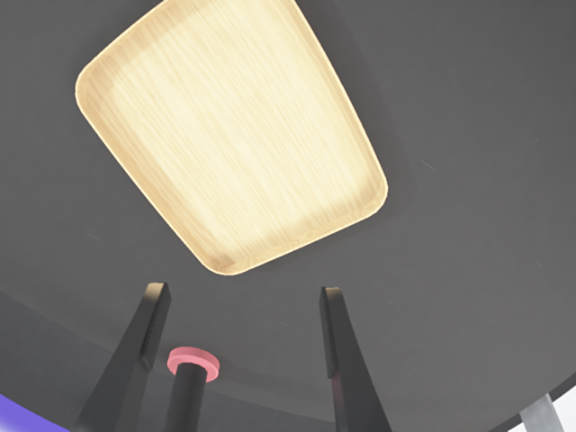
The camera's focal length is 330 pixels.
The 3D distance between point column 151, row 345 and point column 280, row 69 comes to 256 mm.
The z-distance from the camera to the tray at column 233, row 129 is 311 mm.
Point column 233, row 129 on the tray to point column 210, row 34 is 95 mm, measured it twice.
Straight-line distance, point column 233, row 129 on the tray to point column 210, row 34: 95 mm.
